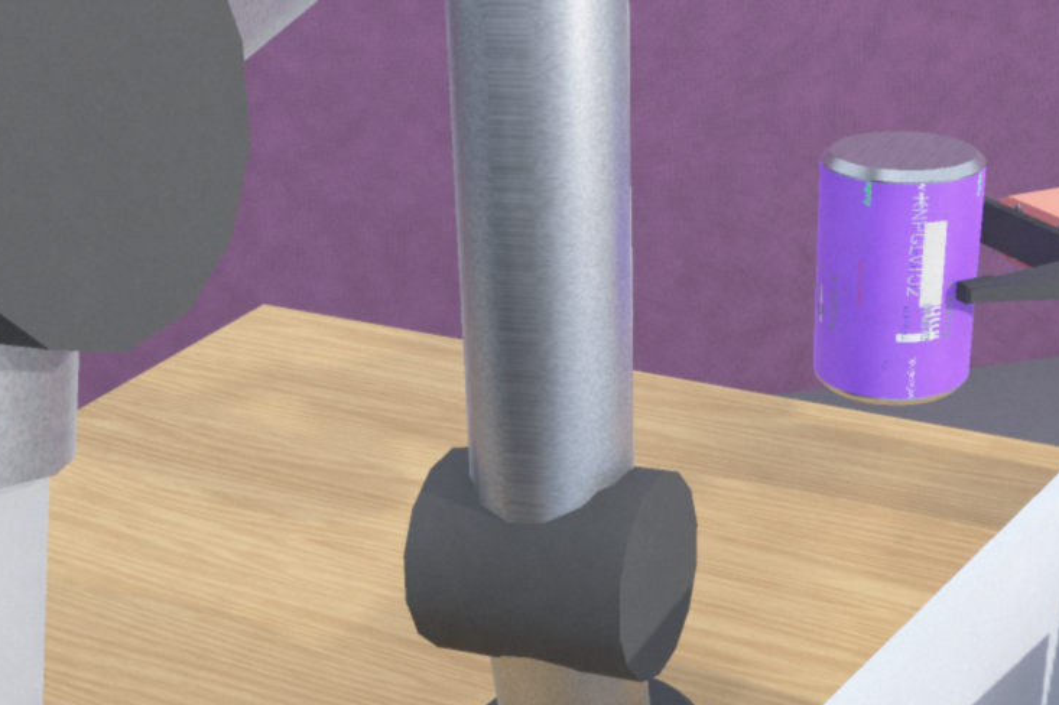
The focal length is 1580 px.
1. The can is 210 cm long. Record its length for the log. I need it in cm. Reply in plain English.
It looks closer to 12.5 cm, so I'd double-check that 210 cm.
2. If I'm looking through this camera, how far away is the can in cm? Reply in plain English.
Looks like 69.8 cm.
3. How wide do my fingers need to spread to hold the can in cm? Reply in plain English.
Somewhere near 7.2 cm.
